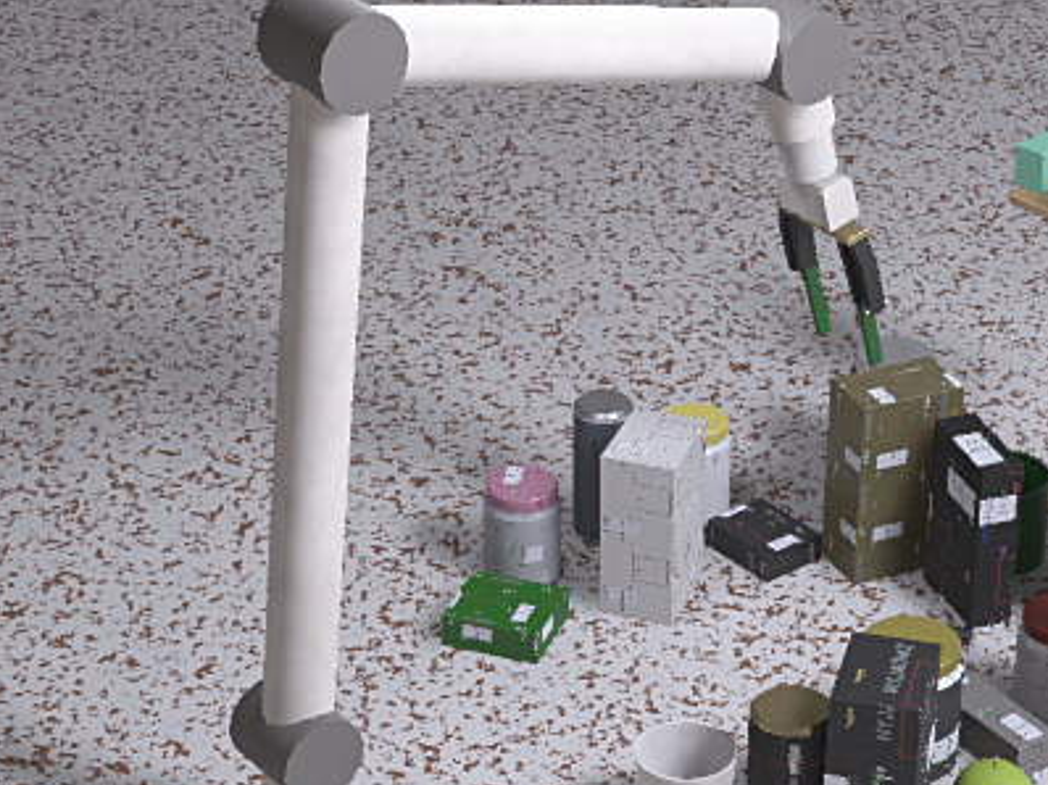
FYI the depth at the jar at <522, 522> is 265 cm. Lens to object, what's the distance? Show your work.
Distance from the camera: about 265.0 cm (your figure)
There's nothing to calculate: the depth is 265.0 cm.
